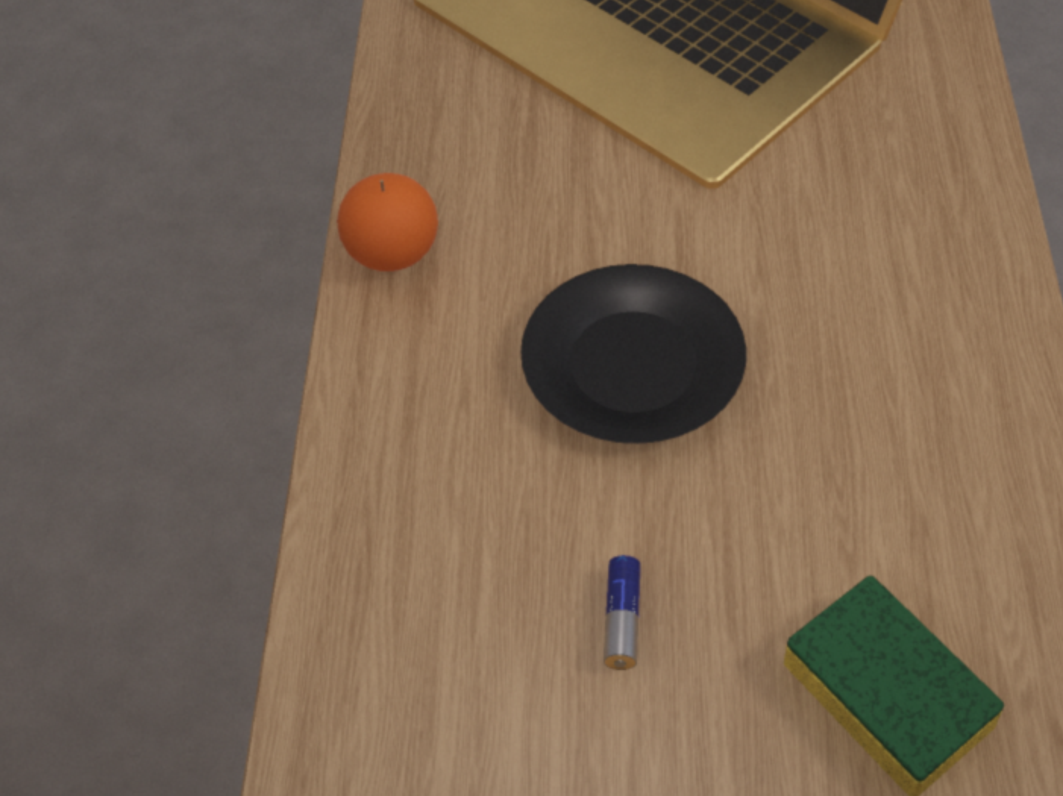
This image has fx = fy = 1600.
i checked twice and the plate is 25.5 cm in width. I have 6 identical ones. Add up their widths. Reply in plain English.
Going by the figure you gave, it's 153 cm.
